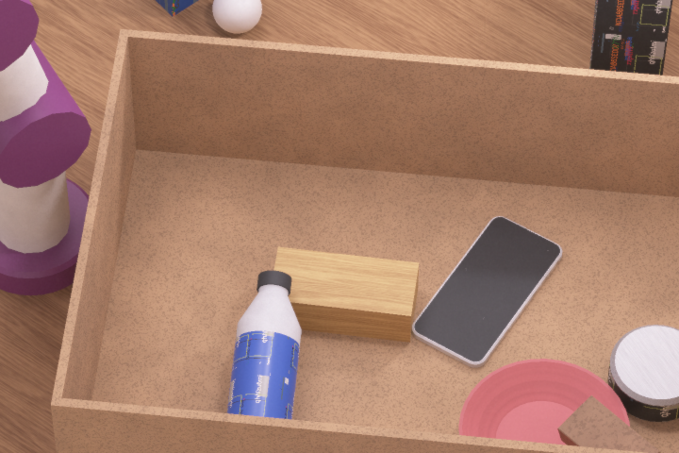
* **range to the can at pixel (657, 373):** 2.9 metres
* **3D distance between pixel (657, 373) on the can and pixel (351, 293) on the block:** 0.3 metres
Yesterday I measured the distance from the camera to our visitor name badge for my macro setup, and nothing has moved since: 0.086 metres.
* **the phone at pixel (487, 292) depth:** 3 metres
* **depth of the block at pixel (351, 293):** 3 metres
